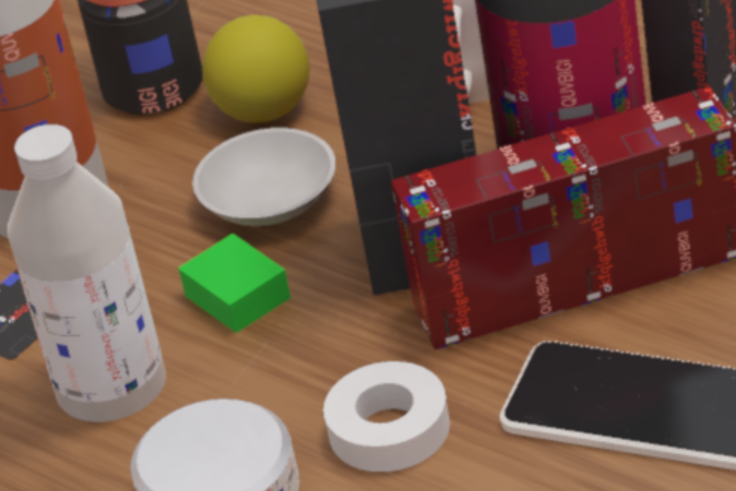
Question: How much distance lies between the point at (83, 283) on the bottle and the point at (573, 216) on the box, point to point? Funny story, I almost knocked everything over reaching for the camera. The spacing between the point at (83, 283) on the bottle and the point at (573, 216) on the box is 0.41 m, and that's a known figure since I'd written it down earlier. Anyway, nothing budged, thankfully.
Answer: 0.41 m

